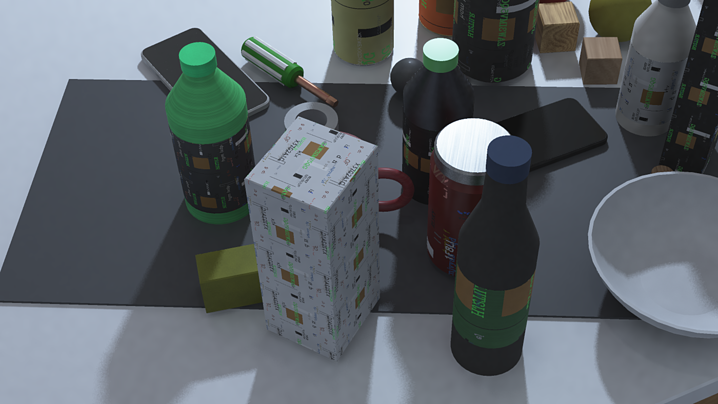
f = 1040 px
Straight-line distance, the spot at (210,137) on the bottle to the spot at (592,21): 46.2 cm.
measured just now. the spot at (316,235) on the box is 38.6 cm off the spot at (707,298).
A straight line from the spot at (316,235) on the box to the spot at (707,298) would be 38.6 cm long.
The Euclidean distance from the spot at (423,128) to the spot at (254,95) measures 25.3 cm.
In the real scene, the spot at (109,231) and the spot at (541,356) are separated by 43.2 cm, point to point.
